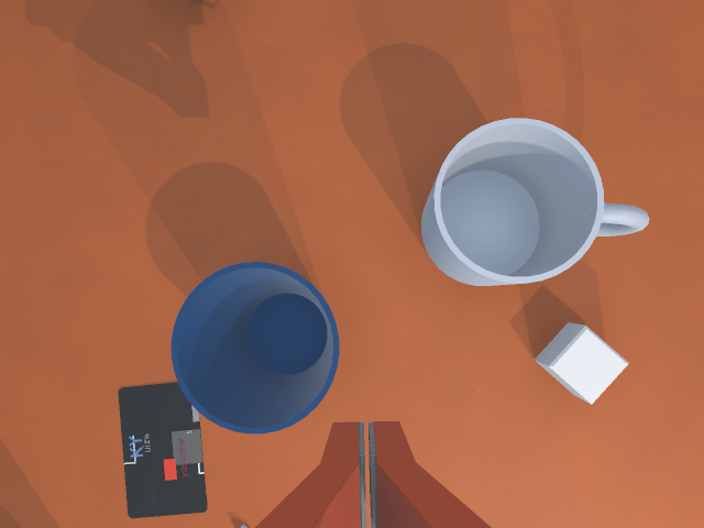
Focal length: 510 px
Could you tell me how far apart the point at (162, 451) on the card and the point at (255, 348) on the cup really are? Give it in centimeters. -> 9.4
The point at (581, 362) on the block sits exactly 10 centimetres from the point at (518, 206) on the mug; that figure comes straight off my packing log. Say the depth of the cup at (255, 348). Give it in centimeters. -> 32.7
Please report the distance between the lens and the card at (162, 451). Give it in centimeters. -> 33
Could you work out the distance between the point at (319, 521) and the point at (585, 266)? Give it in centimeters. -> 27.6
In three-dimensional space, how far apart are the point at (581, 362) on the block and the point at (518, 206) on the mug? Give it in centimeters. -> 10
